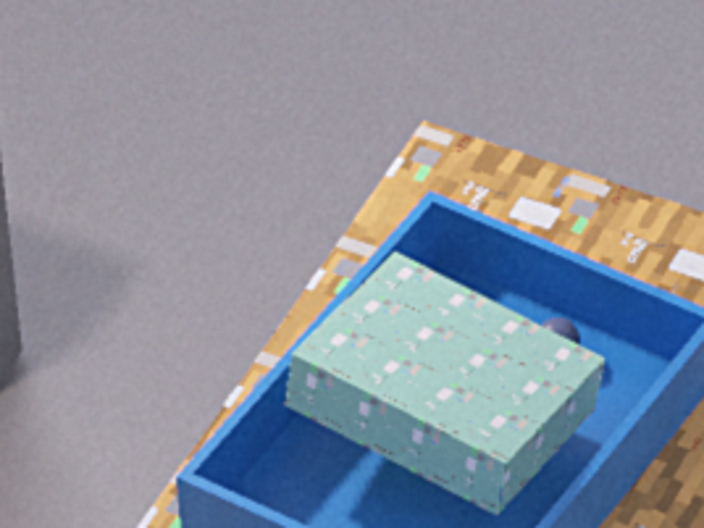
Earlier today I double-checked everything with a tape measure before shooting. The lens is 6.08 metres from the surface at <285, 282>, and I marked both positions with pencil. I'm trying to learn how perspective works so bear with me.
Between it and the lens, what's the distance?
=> 6.08 metres
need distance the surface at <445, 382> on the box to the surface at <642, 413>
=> 0.17 metres
